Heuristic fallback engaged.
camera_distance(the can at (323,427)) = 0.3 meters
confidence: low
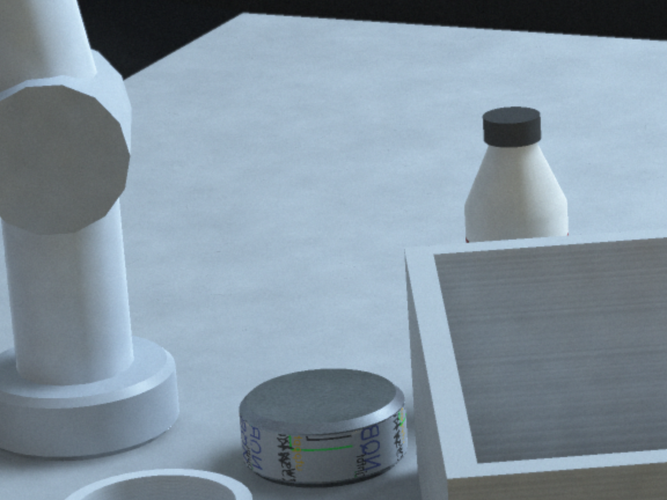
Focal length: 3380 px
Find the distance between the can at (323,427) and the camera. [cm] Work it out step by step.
Physical size ≈ 8.3 cm
Endpoints: (241, 434), (405, 422)
Size in the image = sqrt((405 - 241)^2 + (434 - 422)^2) = 164 px
Distance = focal length * physical size / size in the image = 3380 * 8.3 / 164 = 171.1 cm
